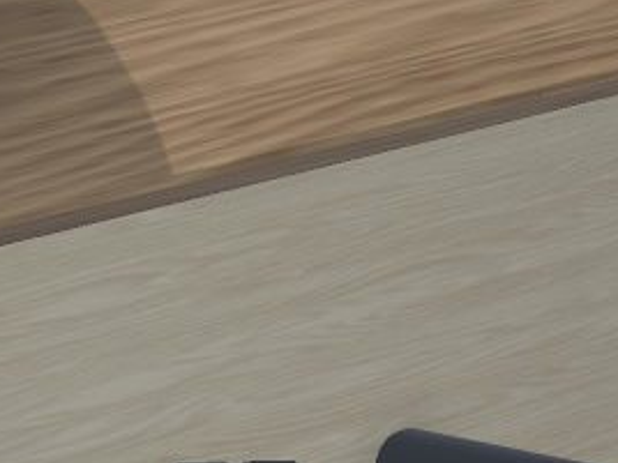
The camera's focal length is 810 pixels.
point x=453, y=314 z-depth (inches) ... 39.4
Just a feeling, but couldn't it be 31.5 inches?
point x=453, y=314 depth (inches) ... 39.4
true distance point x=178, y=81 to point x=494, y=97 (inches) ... 2.8
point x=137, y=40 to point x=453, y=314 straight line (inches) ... 34.1
